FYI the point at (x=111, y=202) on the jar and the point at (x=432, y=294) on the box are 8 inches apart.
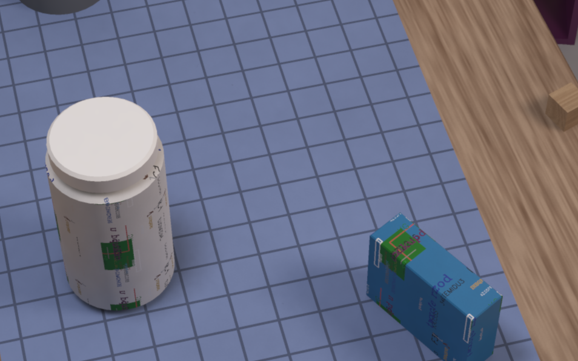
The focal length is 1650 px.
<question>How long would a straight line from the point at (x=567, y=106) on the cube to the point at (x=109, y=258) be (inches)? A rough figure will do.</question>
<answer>about 14 inches</answer>
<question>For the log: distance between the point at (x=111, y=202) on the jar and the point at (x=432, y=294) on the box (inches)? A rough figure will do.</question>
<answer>8 inches</answer>
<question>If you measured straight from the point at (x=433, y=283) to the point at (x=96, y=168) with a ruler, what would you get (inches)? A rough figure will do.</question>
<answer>about 8 inches</answer>
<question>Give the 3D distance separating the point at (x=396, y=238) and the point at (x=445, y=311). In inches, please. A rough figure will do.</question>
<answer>about 2 inches</answer>
